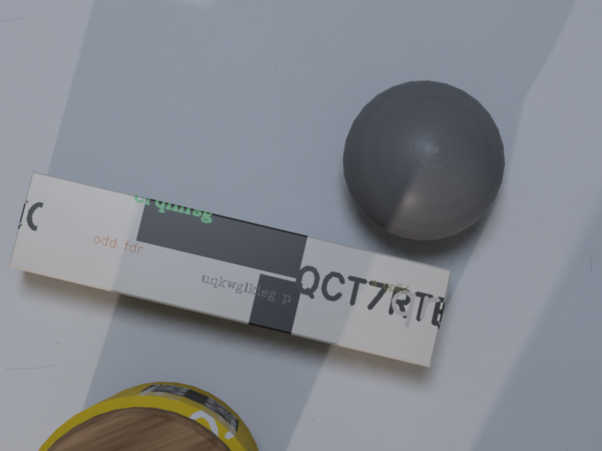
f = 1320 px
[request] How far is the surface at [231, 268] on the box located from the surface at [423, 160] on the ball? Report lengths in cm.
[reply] 9.1
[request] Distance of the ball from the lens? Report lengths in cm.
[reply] 51.6
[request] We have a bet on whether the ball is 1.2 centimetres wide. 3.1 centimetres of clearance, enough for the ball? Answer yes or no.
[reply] No
